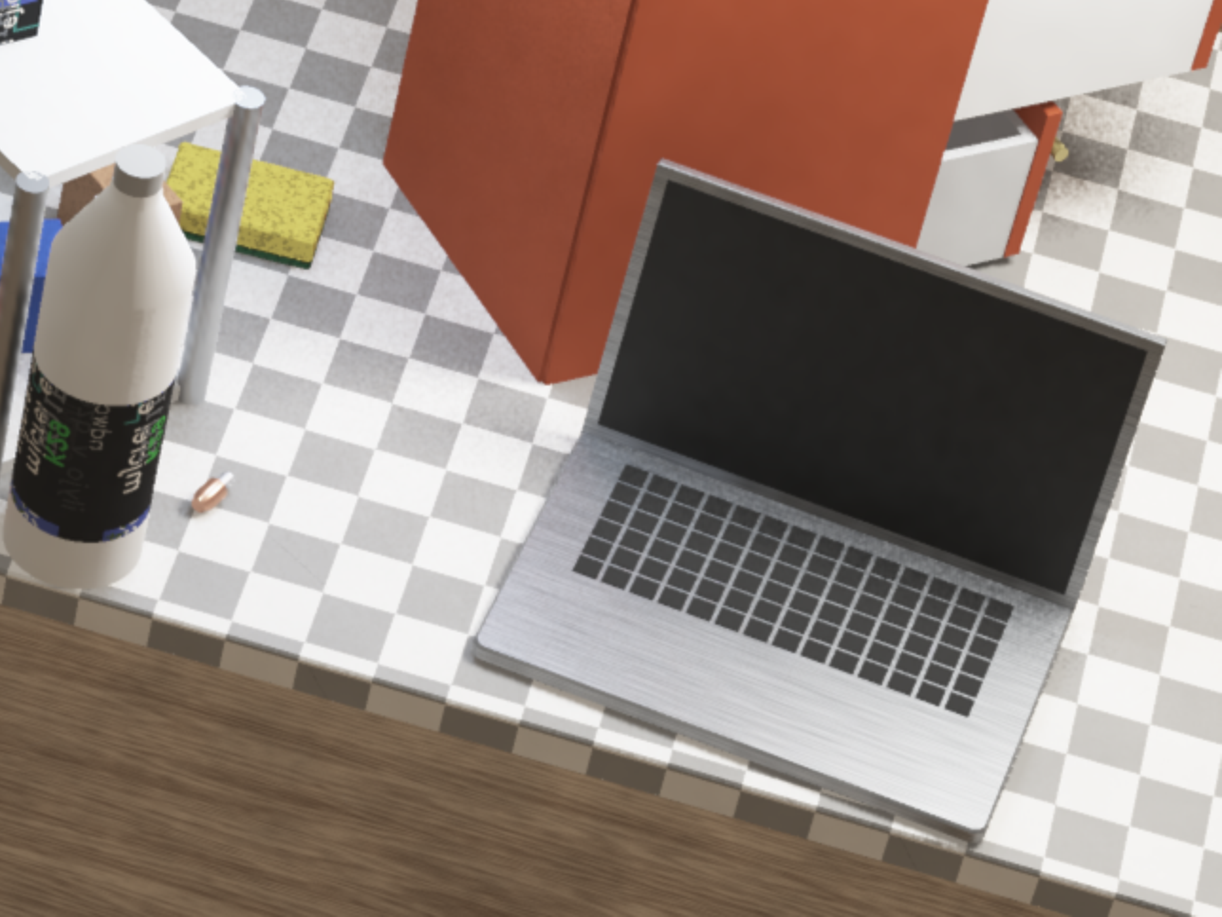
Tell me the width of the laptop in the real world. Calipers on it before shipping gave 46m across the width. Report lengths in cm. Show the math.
46m can't be right, so I'll go by the picture.
Depth ≈ 383.9 cm
Edges: (586, 410), (1078, 594)
Apparent size = √((1078 − 586)² + (594 − 410)²) = 525 px
Focal length ≈ 6010 px
True size = depth × apparent size / focal length = 383.9 × 525 / 6010 = 33.5 cm
